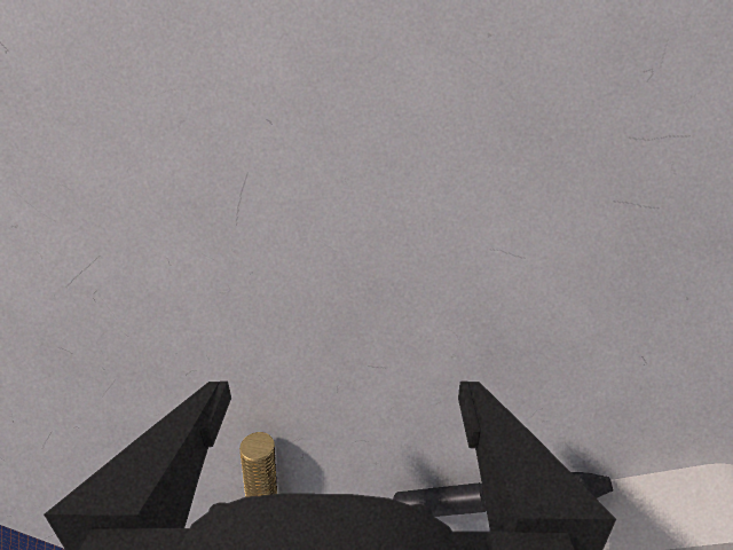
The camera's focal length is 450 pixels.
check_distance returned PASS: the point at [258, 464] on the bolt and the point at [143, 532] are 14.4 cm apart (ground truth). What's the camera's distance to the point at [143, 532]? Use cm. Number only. 10.8
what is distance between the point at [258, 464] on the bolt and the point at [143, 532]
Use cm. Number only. 14.4
